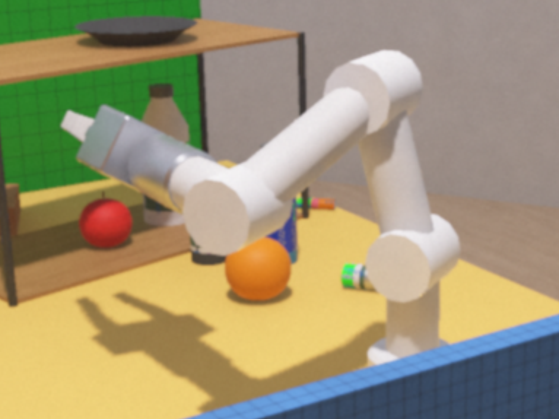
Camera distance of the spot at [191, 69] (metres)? 1.87 meters
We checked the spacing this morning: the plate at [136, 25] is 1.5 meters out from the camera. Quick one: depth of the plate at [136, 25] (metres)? 1.5 meters
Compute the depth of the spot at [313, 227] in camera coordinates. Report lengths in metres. 1.53 meters
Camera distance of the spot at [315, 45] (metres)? 4.56 meters
